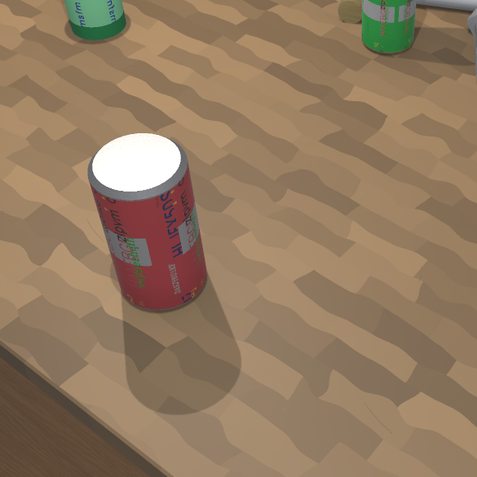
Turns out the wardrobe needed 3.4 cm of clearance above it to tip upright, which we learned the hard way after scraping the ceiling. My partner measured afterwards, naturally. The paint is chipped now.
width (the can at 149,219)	6.4 cm
